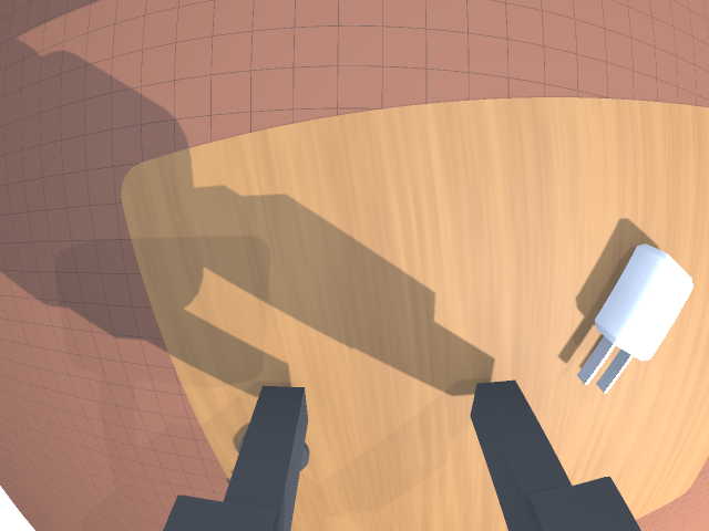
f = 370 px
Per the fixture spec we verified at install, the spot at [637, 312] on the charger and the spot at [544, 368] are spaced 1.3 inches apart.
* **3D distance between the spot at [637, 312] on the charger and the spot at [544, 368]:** 1.3 inches.
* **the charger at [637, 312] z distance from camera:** 3 inches.
